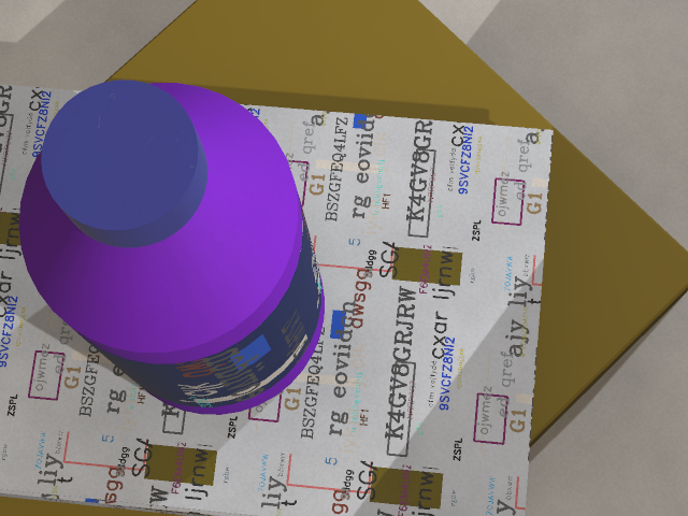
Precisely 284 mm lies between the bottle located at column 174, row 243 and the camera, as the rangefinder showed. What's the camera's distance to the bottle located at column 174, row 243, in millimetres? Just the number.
284

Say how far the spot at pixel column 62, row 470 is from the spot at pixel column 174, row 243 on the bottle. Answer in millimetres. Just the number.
133

